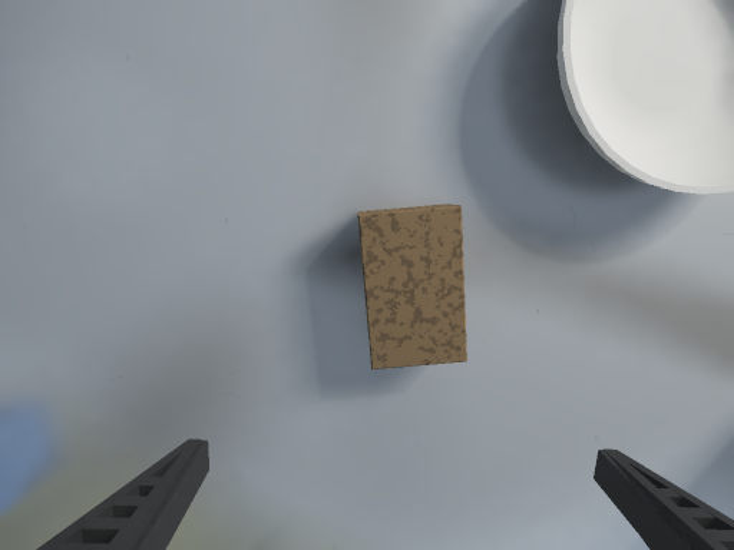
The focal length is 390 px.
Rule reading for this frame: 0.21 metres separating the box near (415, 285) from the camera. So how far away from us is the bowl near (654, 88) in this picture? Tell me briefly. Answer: 0.223 metres from the camera.
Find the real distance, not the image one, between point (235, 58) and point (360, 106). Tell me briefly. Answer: 0.074 metres
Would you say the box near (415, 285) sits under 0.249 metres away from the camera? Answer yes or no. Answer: Yes
